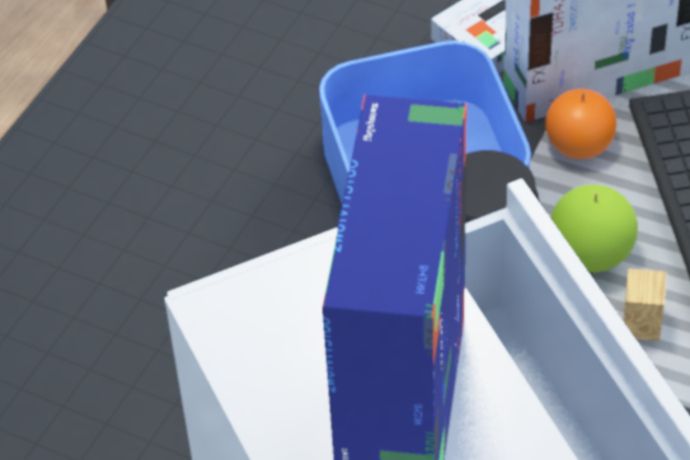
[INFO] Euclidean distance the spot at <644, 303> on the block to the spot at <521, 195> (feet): 0.9
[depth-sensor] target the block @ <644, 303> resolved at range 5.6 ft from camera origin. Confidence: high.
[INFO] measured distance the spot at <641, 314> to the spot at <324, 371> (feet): 1.4
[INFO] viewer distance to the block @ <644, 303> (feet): 5.6
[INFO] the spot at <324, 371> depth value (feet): 4.5
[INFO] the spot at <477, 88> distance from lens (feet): 6.2
